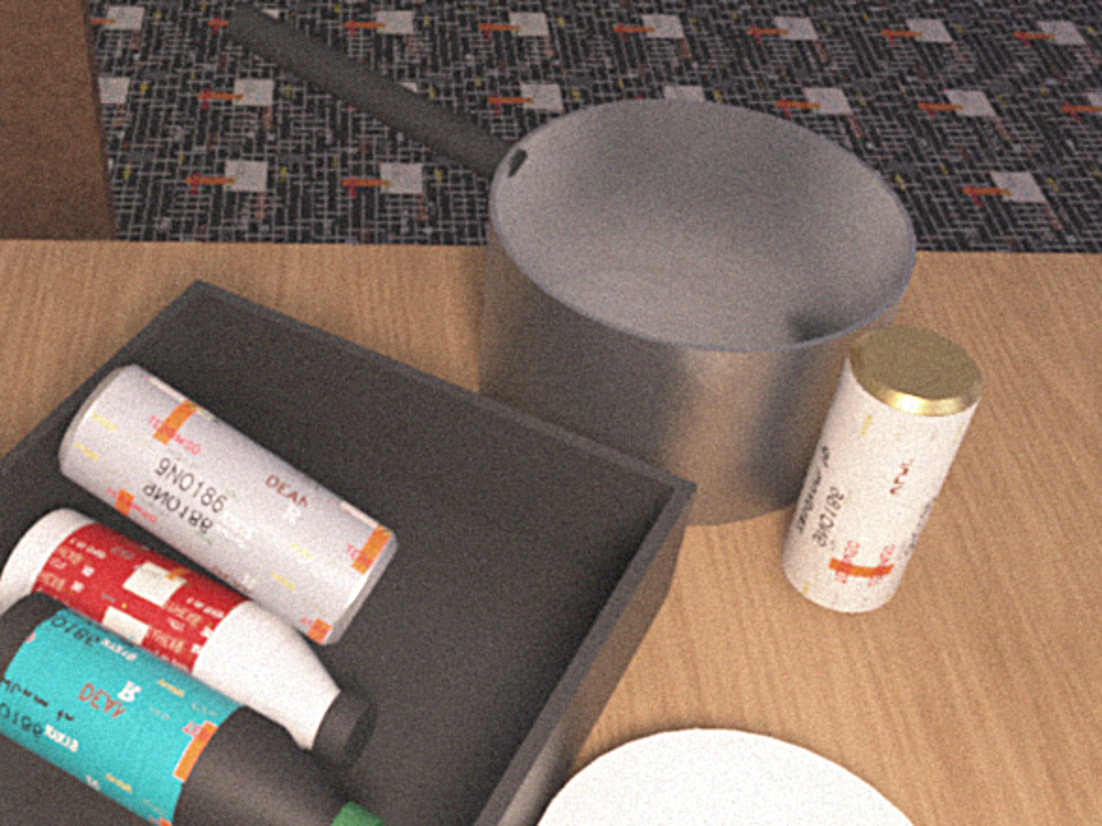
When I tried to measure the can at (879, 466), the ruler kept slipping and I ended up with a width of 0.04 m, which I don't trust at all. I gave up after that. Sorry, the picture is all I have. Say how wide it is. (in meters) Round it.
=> ~0.05 m
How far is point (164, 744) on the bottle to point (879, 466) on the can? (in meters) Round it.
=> ~0.31 m
